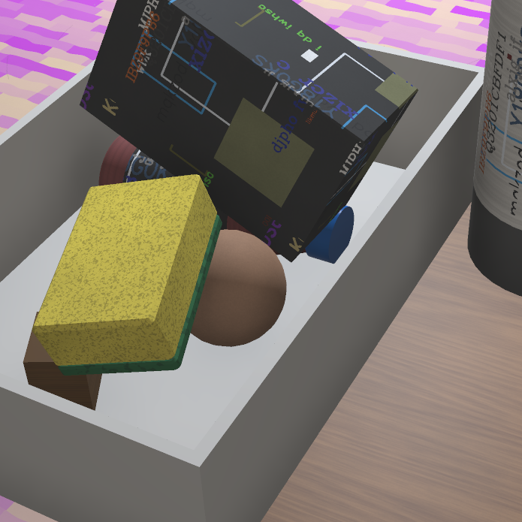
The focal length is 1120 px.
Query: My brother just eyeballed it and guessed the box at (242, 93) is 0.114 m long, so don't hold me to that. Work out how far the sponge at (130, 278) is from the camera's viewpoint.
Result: about 0.465 m
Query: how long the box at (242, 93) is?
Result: about 0.138 m
